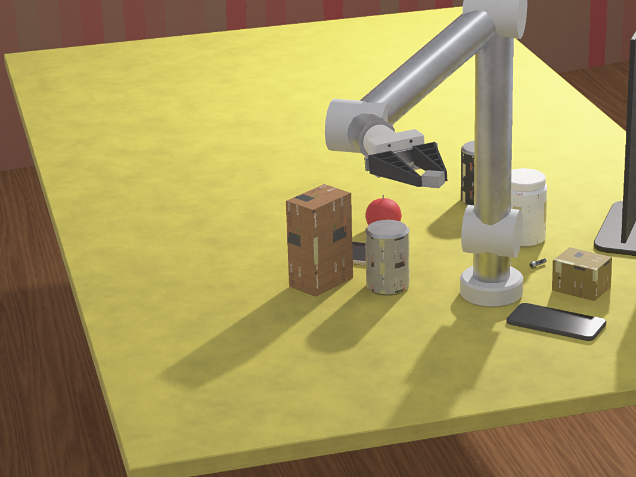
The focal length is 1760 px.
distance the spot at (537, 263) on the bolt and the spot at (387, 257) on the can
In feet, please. 0.9 feet.
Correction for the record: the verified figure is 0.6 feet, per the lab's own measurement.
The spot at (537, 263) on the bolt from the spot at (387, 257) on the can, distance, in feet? 0.6 feet.
